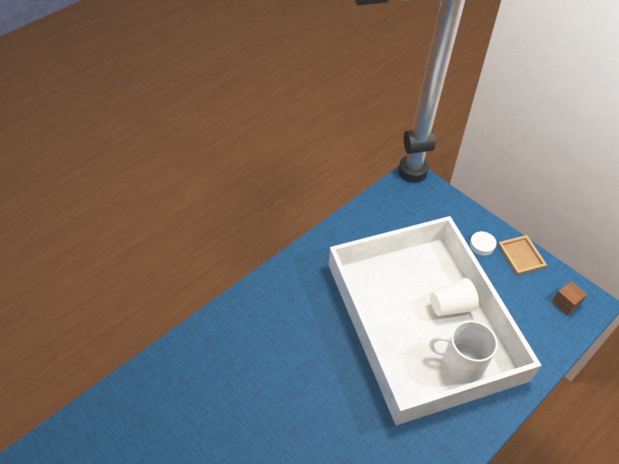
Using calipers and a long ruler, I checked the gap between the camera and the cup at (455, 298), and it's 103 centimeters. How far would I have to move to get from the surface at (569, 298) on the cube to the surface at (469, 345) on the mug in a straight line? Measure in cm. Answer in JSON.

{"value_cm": 20}

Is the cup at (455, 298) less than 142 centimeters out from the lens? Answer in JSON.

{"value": true}

